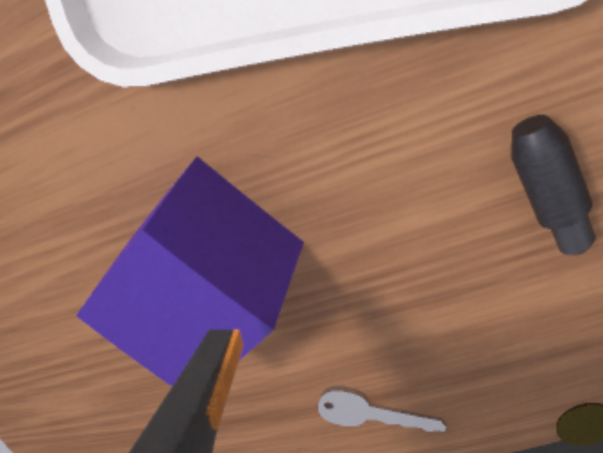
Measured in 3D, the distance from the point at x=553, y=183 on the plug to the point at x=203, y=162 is 0.108 meters.
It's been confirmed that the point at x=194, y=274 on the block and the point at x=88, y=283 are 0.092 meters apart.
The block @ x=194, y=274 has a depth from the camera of 0.183 meters.
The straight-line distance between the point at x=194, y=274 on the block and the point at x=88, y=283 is 0.092 meters.
